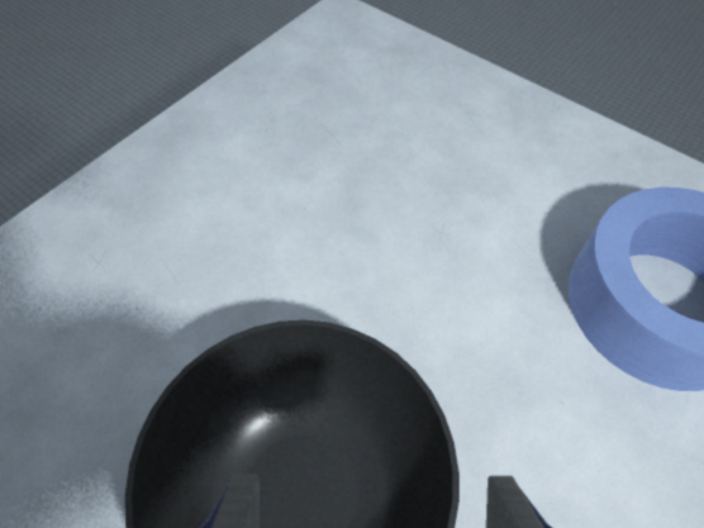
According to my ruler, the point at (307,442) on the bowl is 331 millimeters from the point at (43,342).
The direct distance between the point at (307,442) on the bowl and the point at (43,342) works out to 331 millimeters.
